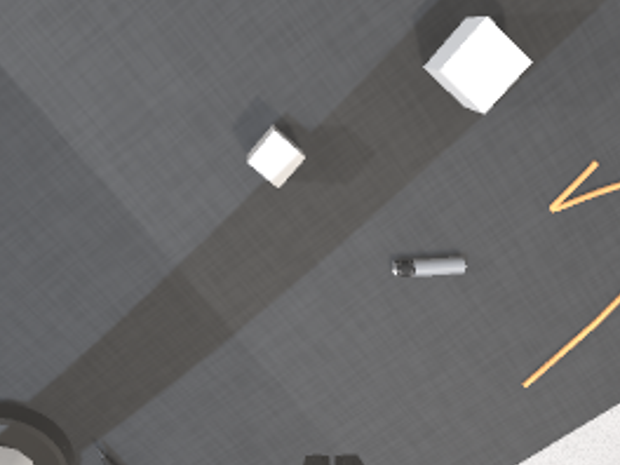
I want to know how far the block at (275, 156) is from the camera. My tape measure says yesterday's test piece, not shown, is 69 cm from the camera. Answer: 37.9 cm.
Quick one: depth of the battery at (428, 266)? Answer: 42.2 cm.
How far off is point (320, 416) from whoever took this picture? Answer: 45.7 cm.
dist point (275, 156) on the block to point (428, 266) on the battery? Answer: 12.2 cm.
